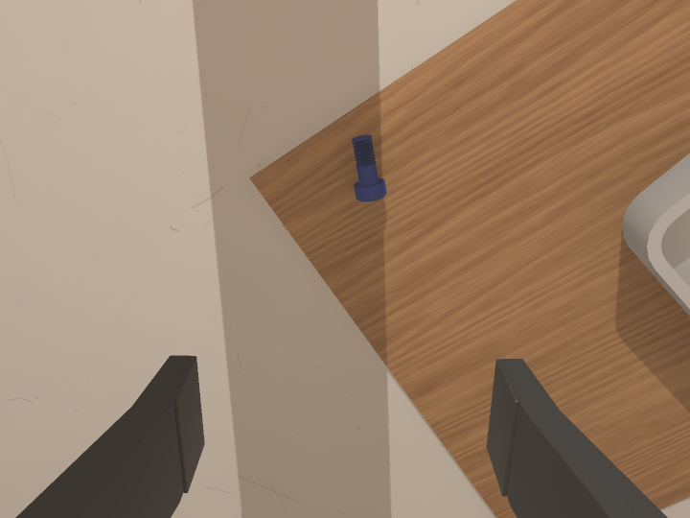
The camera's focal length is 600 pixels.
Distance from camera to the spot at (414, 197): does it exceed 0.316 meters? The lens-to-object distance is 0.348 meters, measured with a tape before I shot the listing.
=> Yes
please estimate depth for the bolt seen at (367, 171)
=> ~0.328 meters
